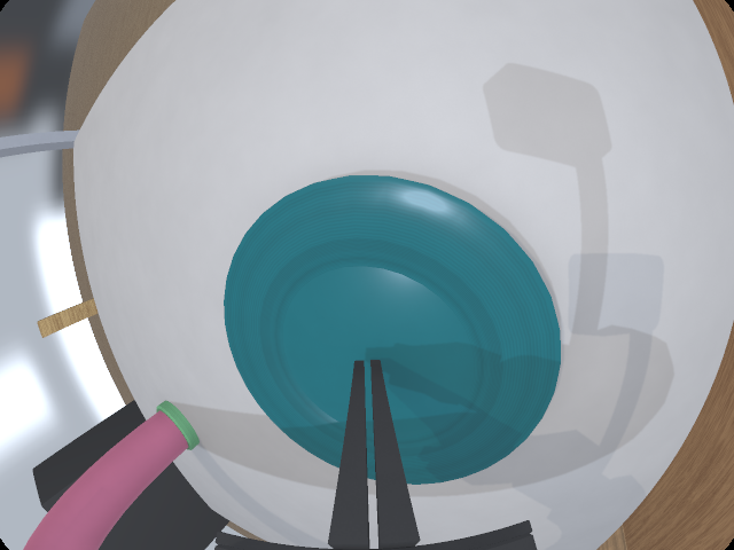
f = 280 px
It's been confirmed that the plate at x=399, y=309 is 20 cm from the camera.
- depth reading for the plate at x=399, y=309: 20 cm
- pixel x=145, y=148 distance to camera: 26.9 cm
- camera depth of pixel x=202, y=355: 32.2 cm
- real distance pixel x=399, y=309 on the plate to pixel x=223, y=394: 29.6 cm
